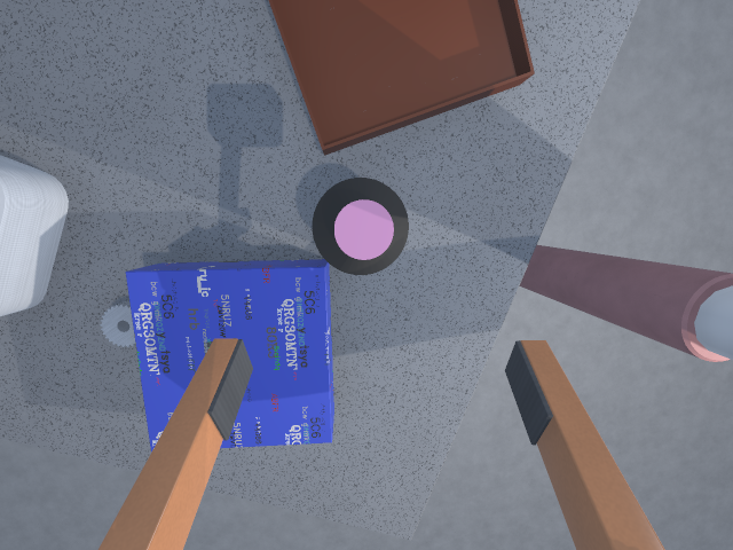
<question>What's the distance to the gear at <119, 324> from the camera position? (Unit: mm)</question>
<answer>Approximately 296 millimeters.</answer>
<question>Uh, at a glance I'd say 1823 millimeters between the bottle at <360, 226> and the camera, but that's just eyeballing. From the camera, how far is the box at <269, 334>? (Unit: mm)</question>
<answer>I'd estimate 271 millimeters.</answer>
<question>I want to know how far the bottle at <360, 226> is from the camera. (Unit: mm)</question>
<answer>167 millimeters or so.</answer>
